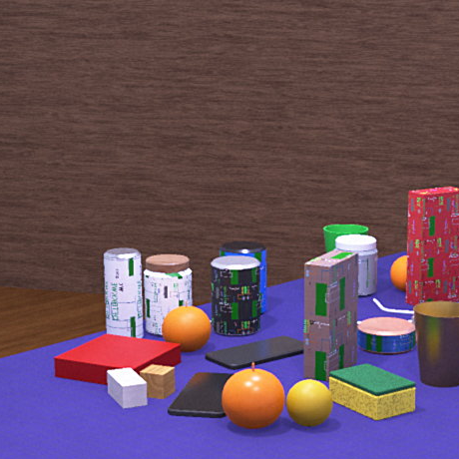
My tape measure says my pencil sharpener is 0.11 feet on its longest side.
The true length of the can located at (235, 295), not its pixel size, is 0.4 feet.
